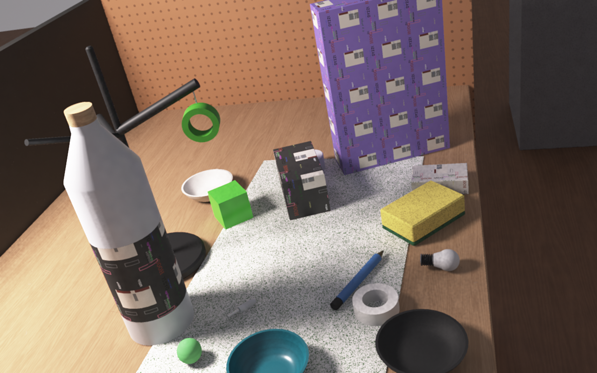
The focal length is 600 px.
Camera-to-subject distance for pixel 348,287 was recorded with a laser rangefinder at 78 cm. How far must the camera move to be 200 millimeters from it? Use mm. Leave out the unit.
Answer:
580
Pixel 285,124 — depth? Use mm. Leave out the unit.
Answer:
1279
